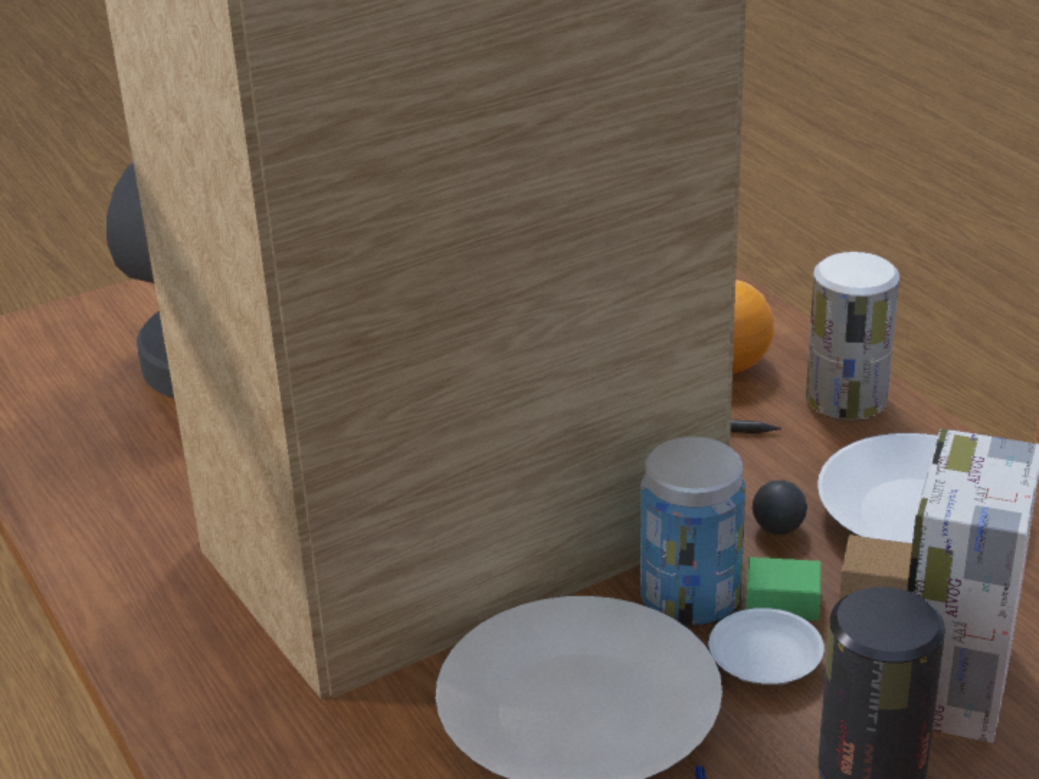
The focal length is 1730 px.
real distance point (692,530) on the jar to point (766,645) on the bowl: 0.098 m
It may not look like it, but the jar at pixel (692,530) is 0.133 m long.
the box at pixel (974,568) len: 0.195 m
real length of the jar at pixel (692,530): 0.133 m
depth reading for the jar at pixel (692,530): 1.172 m
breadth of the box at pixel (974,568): 0.067 m
